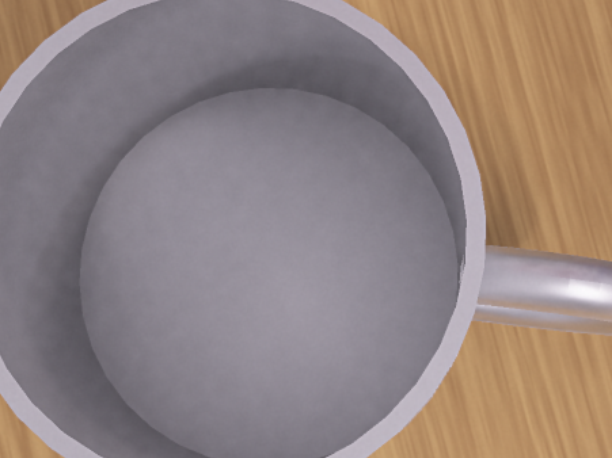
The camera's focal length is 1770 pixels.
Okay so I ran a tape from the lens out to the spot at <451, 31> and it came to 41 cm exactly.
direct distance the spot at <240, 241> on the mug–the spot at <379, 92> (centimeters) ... 6
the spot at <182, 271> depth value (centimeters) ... 40
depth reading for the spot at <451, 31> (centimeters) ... 41
